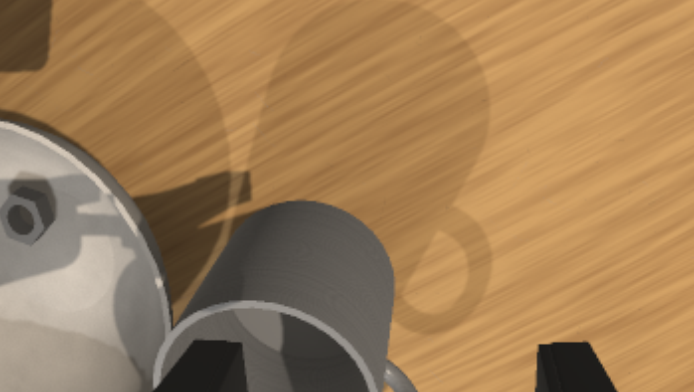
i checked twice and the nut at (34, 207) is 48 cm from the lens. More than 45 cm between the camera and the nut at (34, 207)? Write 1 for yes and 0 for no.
1
